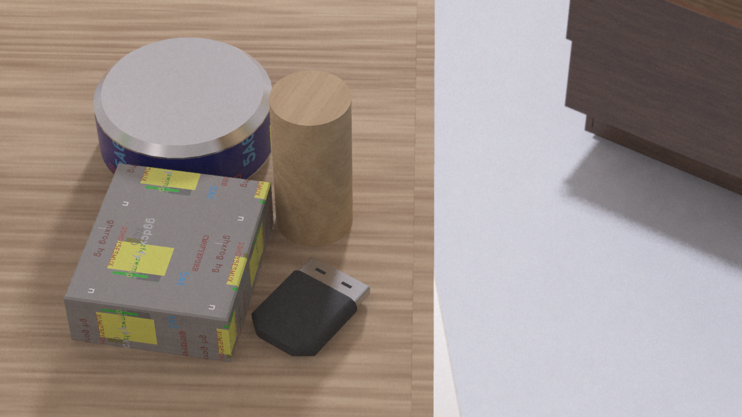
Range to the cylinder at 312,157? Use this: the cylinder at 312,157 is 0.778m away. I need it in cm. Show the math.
Depth ≈ 77.8 cm (given)
Answer: 77.8 cm
